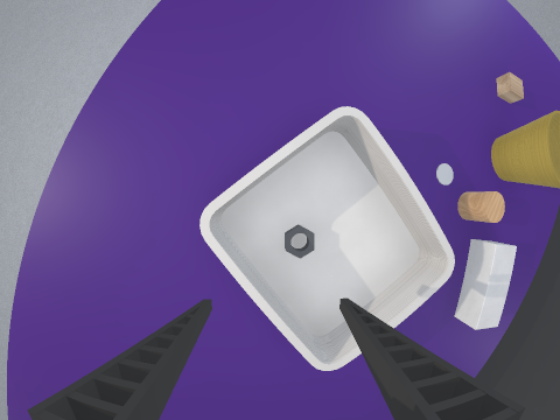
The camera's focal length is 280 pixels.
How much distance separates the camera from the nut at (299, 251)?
approx. 24.2 cm
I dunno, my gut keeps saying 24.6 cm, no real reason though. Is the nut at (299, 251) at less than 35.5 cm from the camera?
yes
